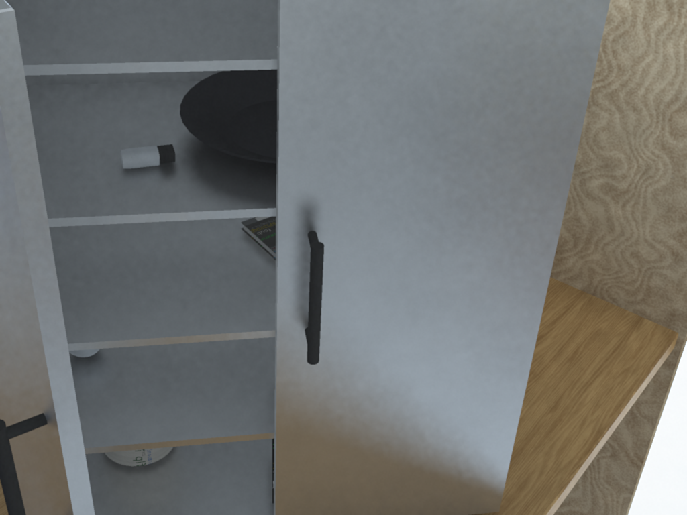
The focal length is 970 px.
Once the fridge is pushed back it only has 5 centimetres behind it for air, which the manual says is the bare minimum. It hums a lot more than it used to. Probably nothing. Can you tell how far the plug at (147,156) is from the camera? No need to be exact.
Approx. 85 centimetres.

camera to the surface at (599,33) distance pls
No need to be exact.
Approx. 75 centimetres.

